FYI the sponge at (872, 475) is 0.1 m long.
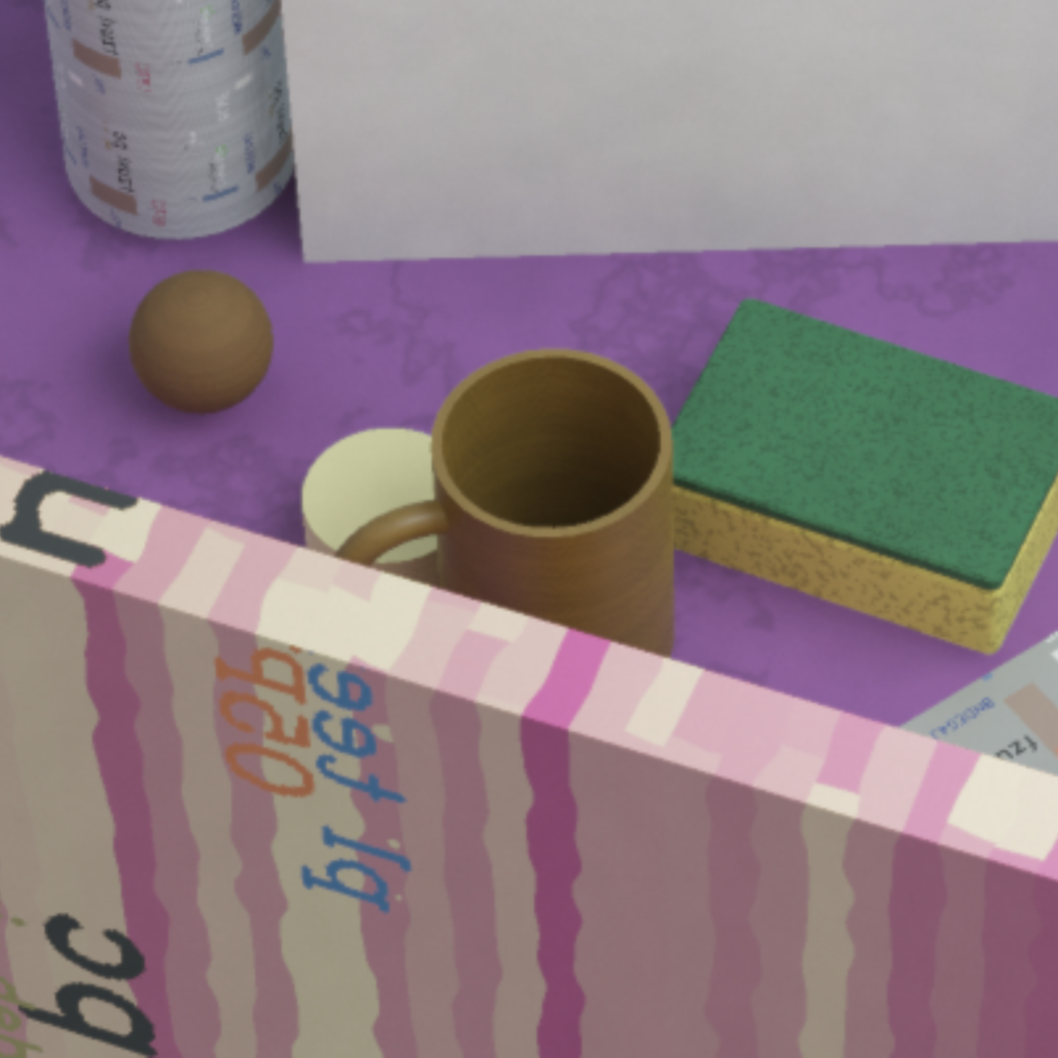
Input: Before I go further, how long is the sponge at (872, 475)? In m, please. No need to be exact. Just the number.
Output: 0.1
